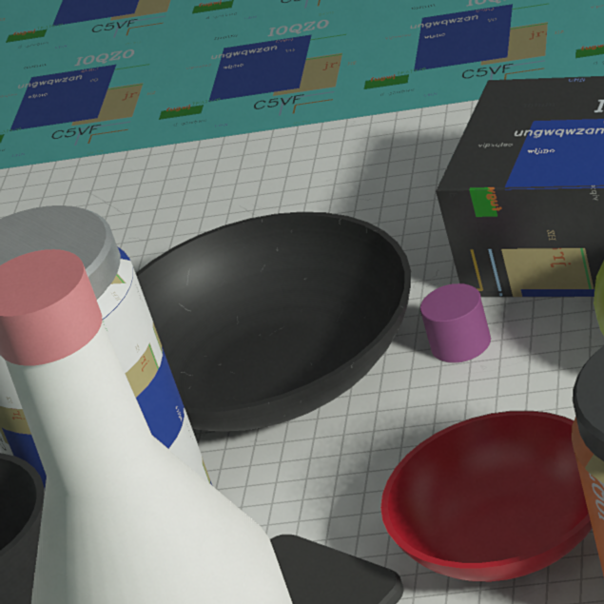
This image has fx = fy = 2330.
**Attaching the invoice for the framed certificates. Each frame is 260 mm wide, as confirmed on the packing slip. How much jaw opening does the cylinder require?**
28 mm

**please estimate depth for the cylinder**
1056 mm

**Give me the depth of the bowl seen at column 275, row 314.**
1123 mm

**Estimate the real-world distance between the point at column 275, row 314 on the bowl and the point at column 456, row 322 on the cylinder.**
111 mm

